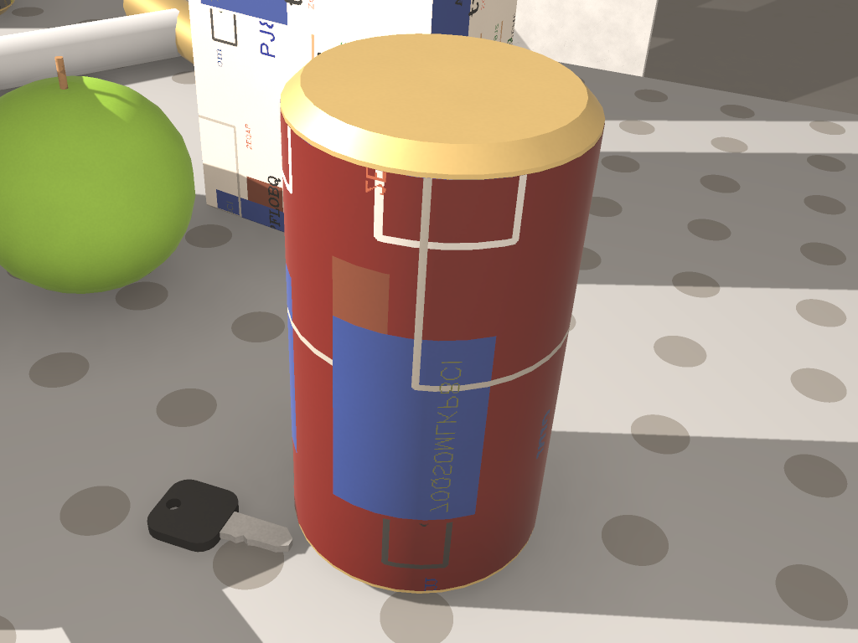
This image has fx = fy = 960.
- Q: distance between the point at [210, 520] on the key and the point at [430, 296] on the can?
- The distance is about 105 mm.
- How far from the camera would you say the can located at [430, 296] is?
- That's 184 mm.
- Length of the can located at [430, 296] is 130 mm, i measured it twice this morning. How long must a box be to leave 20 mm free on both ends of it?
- Going by the figure you gave, it's 170 mm.
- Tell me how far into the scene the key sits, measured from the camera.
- 248 mm from the camera.
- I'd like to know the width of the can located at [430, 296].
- 62 mm
